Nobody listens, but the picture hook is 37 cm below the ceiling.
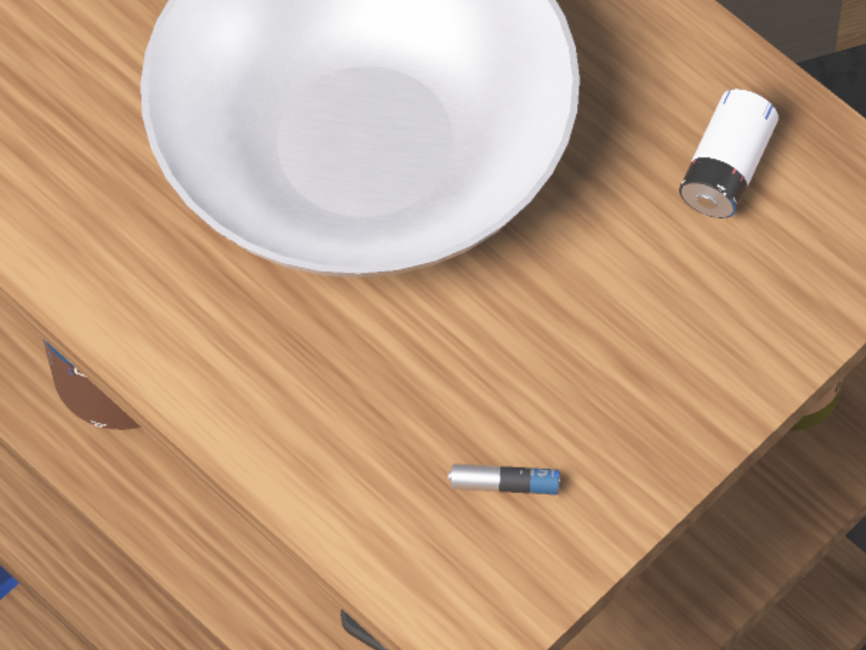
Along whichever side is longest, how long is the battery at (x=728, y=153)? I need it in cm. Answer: 6
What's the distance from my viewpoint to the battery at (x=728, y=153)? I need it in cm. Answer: 151
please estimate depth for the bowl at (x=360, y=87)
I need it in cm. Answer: 155
